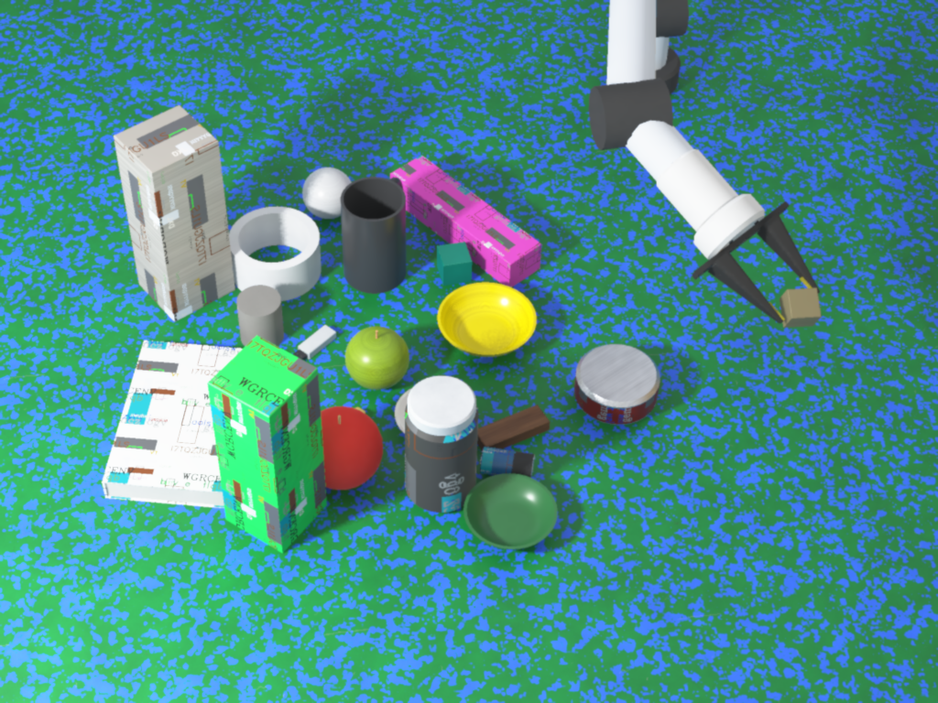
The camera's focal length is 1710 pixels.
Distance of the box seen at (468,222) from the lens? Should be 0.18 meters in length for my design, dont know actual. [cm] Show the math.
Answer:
Real span ≈ 19.9 cm
Opposite edges: (395, 170), (533, 272)
Apparent span = √((533 − 395)² + (272 − 170)²) = 172 px
Depth = focal length × real span / apparent span = 1710 × 19.9 / 172 = 197.8 cm
